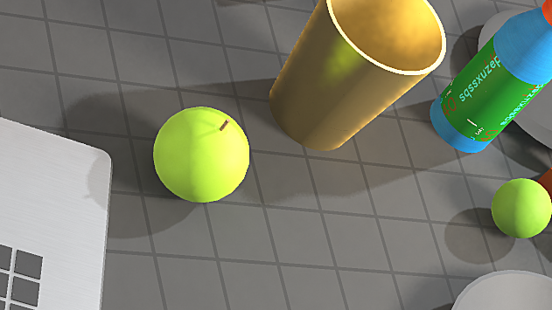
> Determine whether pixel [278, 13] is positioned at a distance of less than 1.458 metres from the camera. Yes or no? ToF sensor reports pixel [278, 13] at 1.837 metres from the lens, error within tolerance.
no
